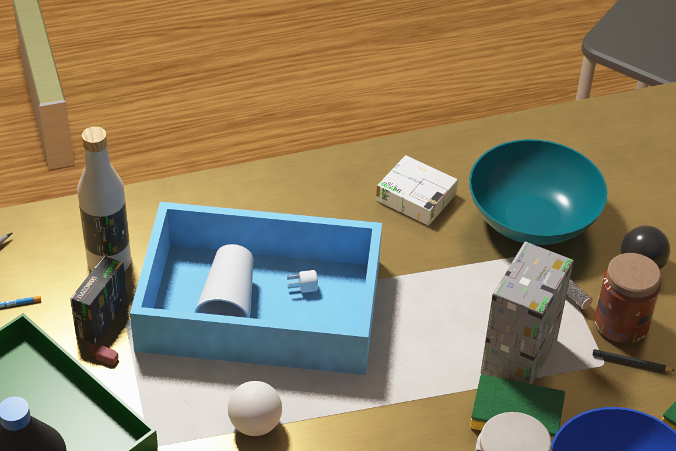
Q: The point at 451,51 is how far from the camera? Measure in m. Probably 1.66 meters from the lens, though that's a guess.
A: 3.84
